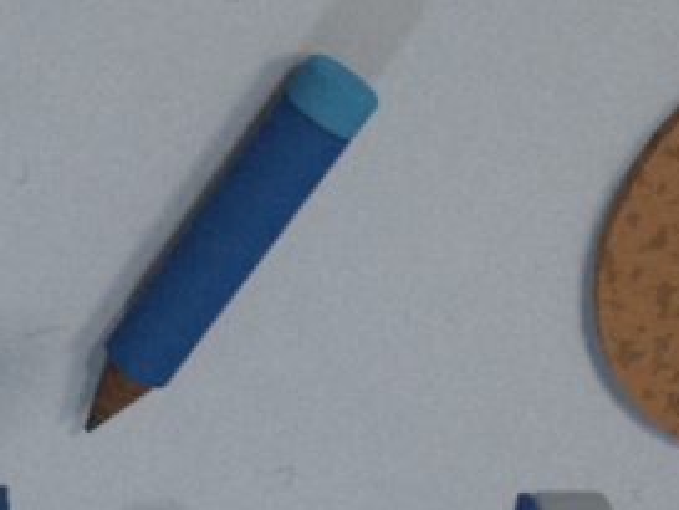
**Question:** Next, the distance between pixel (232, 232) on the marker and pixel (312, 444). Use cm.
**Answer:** approx. 6.3 cm

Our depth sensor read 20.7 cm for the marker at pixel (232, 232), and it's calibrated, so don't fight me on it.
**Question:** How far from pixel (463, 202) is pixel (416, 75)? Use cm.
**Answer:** approx. 2.8 cm

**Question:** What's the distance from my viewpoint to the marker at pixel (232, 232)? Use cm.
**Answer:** 20.7 cm

